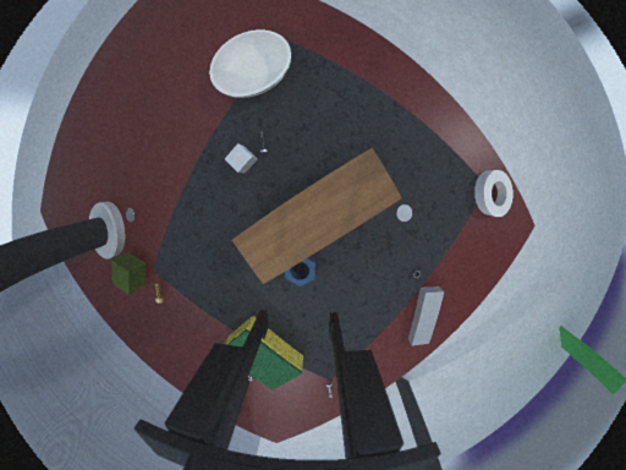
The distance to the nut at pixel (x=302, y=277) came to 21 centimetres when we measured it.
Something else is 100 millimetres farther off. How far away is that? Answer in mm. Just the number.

310

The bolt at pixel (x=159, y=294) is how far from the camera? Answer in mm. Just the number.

224

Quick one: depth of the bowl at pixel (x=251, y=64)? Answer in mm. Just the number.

171

